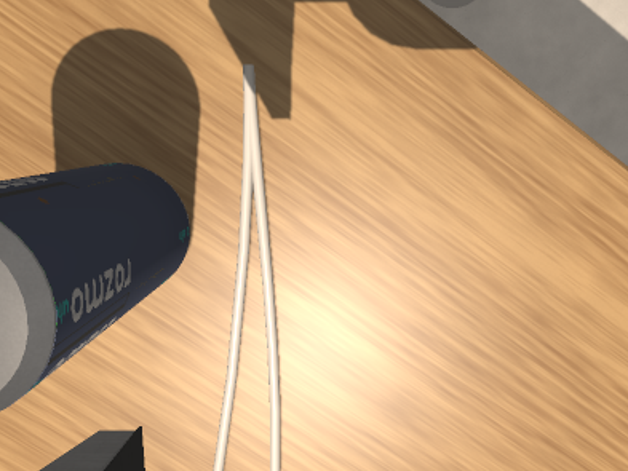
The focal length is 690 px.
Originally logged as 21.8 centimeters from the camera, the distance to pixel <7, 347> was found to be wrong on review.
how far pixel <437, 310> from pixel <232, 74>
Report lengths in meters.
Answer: 0.128
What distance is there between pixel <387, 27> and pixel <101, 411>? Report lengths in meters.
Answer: 0.201
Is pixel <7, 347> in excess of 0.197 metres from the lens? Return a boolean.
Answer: false
